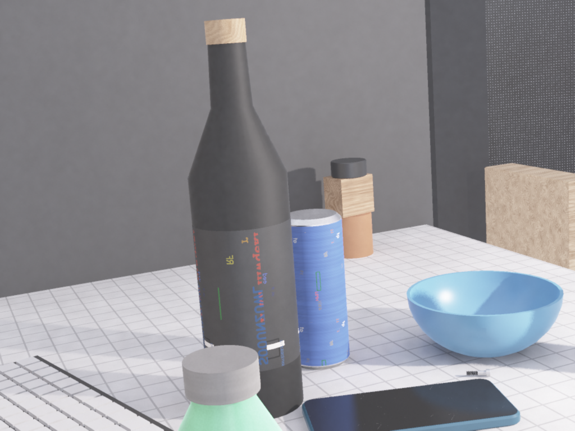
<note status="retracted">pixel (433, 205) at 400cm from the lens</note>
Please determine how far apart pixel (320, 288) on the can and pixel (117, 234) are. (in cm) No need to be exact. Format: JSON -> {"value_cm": 44}
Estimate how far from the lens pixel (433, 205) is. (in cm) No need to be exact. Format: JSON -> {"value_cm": 340}
